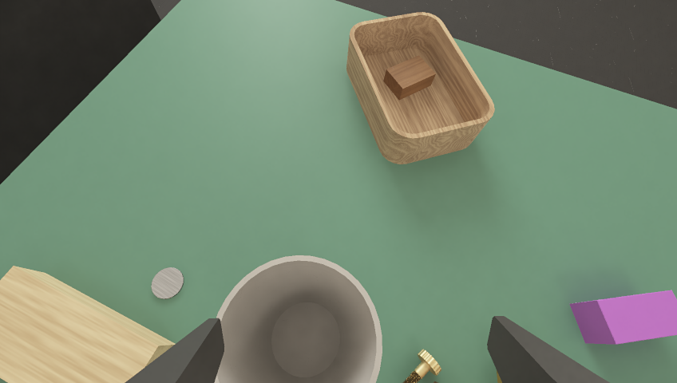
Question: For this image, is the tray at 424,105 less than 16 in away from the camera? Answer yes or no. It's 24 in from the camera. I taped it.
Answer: No

